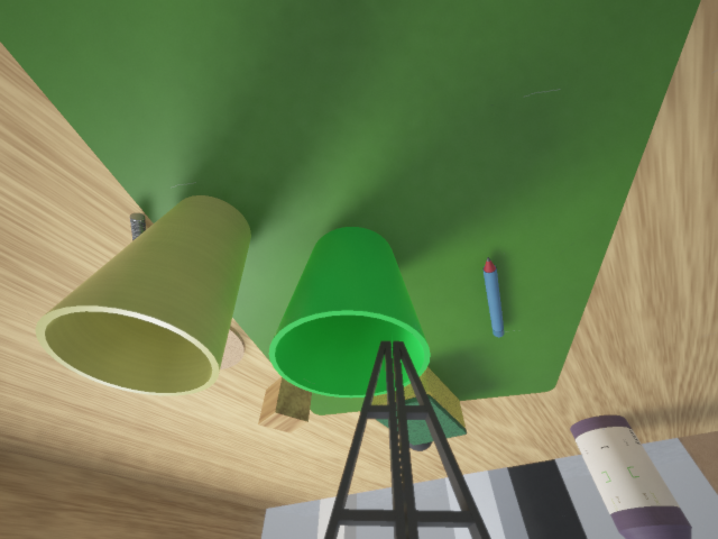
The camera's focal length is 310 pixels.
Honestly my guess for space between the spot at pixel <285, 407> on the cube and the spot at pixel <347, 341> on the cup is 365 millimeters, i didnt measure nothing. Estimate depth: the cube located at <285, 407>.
319 millimeters

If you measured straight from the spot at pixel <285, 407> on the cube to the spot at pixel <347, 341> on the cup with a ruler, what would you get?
157 millimeters

